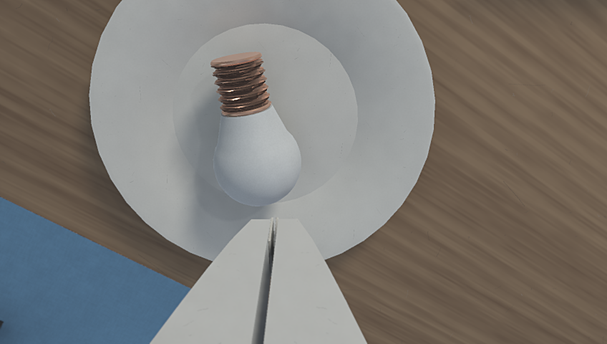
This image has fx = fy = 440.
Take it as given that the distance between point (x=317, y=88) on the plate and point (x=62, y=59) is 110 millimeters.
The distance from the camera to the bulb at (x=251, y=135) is 167 millimeters.
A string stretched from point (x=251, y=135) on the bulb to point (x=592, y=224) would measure 184 millimeters.
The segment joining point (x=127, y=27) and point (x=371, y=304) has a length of 182 millimeters.
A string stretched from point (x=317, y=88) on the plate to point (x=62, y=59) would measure 110 millimeters.
